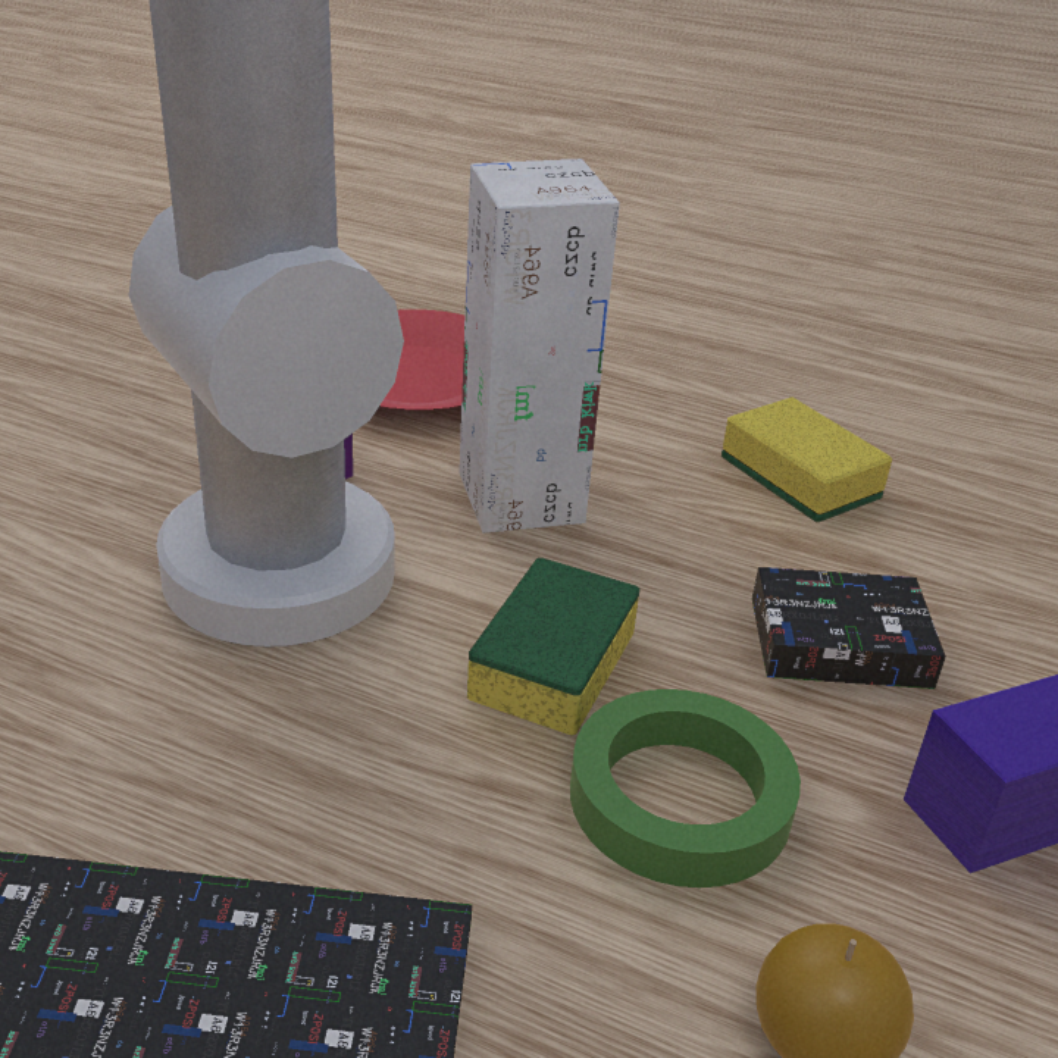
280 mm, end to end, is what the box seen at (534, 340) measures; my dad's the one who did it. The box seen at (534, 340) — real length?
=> 280 mm
